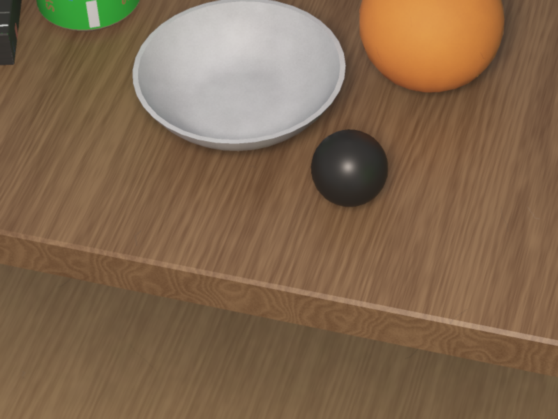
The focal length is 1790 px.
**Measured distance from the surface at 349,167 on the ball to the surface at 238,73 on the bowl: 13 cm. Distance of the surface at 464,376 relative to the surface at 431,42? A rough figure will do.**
76 cm.

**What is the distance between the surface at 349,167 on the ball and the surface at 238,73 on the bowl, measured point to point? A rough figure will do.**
13 cm.

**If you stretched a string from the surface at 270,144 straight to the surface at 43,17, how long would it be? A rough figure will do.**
19 cm.

